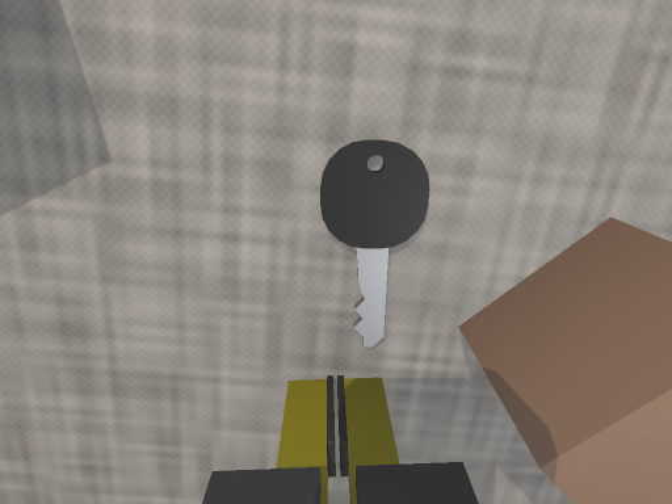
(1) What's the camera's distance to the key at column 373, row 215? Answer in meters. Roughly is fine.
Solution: 0.1 metres
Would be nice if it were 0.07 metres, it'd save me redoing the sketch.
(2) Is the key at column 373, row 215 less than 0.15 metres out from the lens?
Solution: yes
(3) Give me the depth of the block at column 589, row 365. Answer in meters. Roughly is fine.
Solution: 0.08 metres
